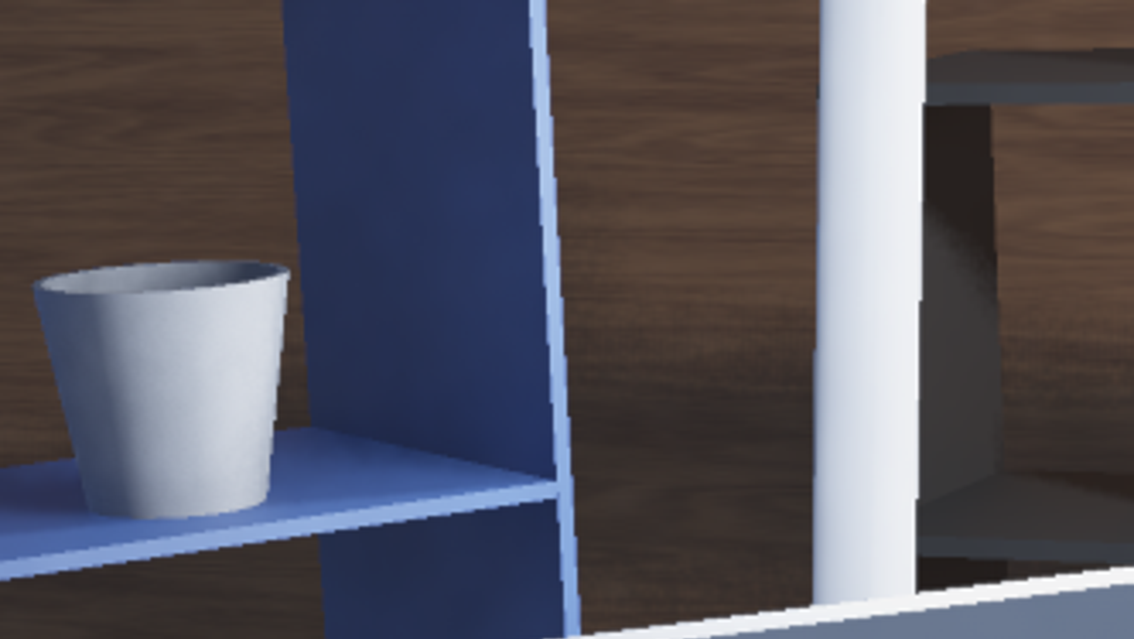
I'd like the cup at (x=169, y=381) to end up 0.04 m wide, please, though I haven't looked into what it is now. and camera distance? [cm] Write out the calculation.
Actual size ≈ 6.9 cm
Edge pixels: (62, 396), (274, 384)
Size in pixels = √((274 - 62)² + (396 - 384)²) = 212 px
Focal length ≈ 4840 px
Distance from the camera = focal length · actual size / size in pixels = 4840 · 6.9 / 212 = 157.5 cm
